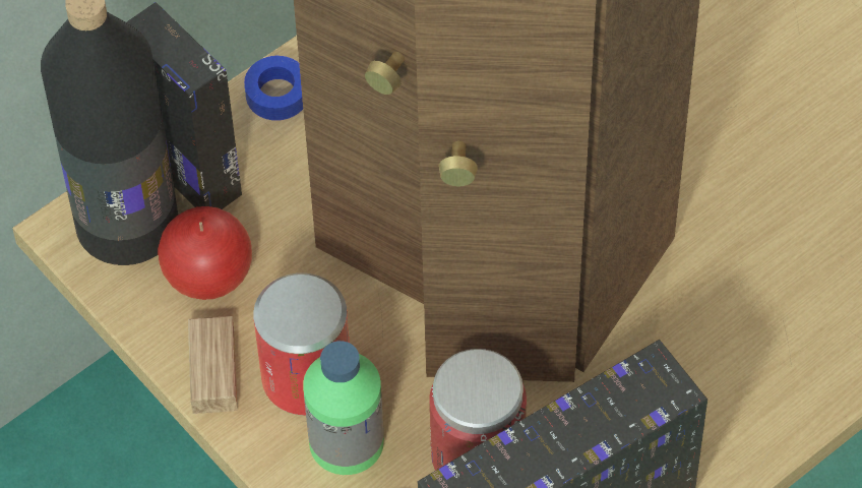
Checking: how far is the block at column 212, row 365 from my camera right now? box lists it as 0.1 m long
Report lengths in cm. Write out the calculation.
Real span = 10.0 cm, as given
Opposite edges: (210, 317), (214, 412)
Apparent span = √((214 - 210)² + (412 - 317)²) = 95 px
Focal length ≈ 2920 px
Depth = focal length · real span / apparent span = 2920 · 10.0 / 95 = 307.4 cm
